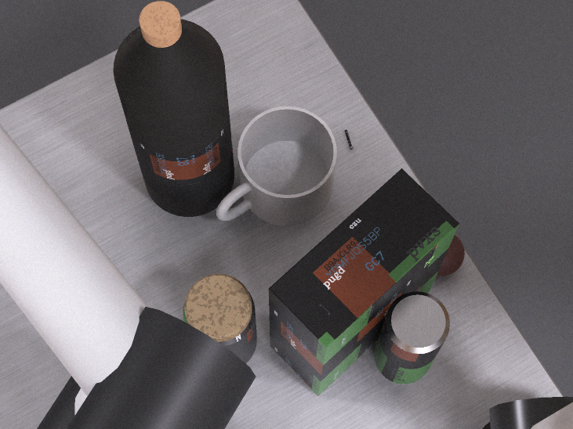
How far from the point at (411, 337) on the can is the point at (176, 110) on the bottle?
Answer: That's roughly 10.4 inches.
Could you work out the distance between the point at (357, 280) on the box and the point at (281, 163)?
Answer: My estimate is 10.6 inches.
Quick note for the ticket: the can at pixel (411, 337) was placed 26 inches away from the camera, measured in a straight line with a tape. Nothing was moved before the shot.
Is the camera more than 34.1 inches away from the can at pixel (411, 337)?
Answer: No
